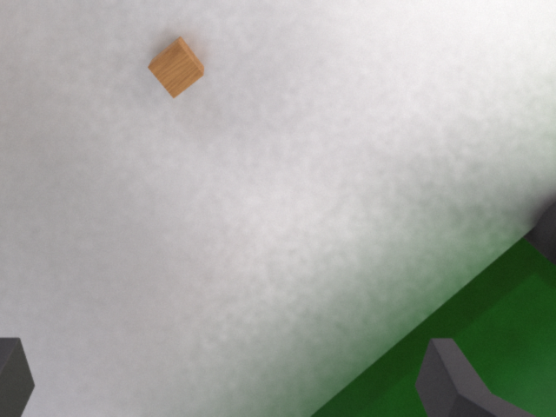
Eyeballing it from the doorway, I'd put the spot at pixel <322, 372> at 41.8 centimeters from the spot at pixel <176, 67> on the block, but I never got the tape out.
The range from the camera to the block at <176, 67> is 33.9 centimeters.
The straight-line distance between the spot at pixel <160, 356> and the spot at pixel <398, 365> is 36.6 centimeters.
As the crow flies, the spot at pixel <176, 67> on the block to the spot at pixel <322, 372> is 41.9 centimeters.
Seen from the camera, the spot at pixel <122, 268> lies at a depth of 45.9 centimeters.
